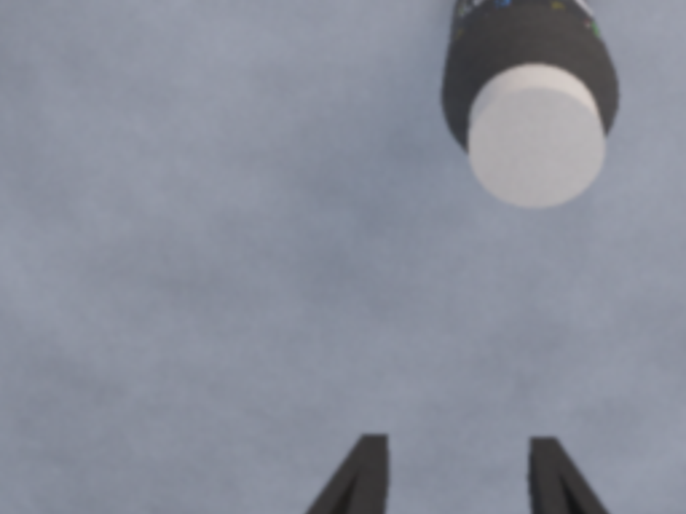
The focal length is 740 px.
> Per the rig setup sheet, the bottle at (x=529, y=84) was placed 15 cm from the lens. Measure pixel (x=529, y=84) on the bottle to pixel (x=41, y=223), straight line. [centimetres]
23.7
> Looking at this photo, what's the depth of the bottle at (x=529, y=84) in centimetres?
15
